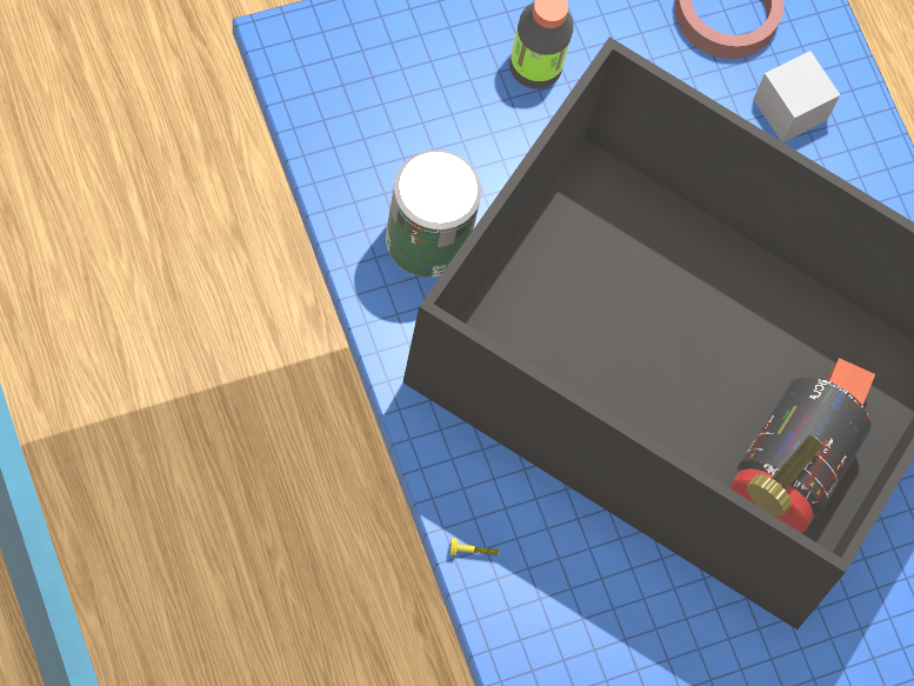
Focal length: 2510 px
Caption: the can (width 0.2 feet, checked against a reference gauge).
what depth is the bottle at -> The depth is 6.2 feet.
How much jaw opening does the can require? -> Based on your figure, 0.2 feet.
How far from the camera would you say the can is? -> The depth is 5.9 feet.
